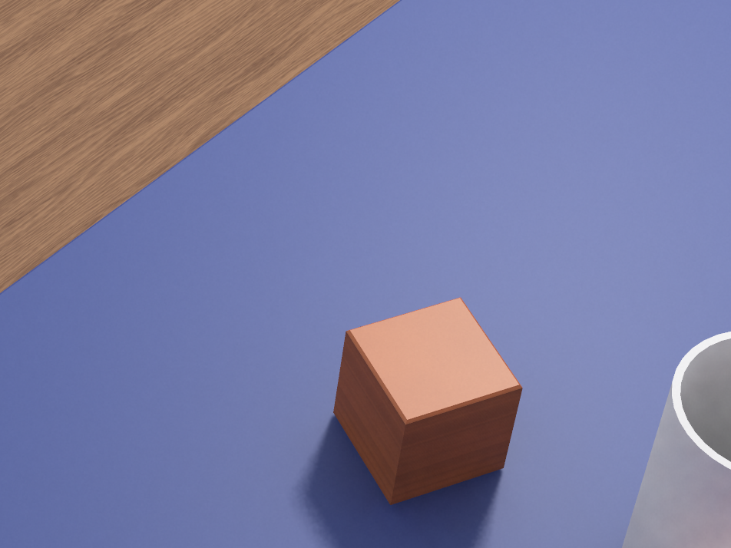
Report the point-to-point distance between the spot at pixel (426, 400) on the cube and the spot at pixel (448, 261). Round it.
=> 13 cm.
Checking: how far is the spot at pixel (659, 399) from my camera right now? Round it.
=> 97 cm.
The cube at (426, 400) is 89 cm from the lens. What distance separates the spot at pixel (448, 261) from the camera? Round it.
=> 101 cm.
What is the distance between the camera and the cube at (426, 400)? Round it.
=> 89 cm.
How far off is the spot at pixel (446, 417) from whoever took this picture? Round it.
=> 89 cm.
